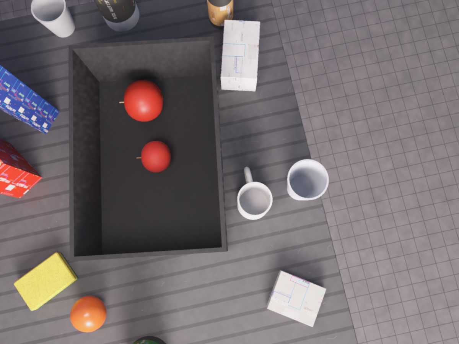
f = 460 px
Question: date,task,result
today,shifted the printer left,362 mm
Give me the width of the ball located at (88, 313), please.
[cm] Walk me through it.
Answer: Distance ≈ 86.9 cm
Edges: (70, 313), (106, 313)
Size in the image = 106 − 70 = 36 px
Real size = distance × size in the image ÷ focal length = 86.9 × 36 ÷ 460 = 6.8 cm
